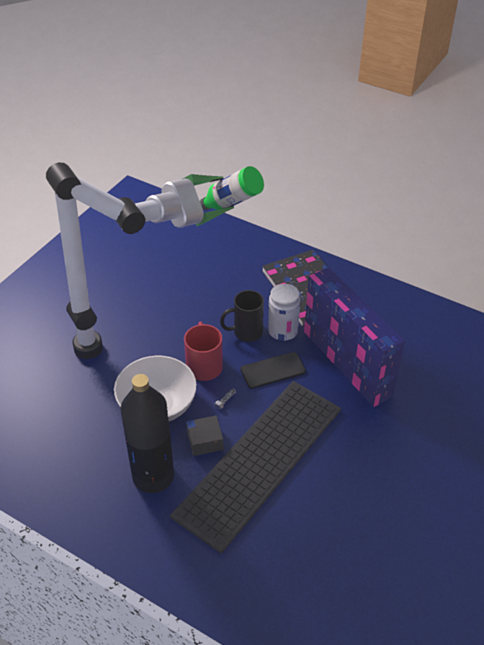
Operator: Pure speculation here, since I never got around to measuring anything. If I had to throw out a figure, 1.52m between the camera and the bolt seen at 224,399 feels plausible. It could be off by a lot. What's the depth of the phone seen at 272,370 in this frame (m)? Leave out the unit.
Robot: 1.89
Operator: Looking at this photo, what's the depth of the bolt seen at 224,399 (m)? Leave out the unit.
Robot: 1.82
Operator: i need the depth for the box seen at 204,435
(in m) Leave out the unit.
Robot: 1.73
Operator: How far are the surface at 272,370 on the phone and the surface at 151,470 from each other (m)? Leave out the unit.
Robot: 0.42
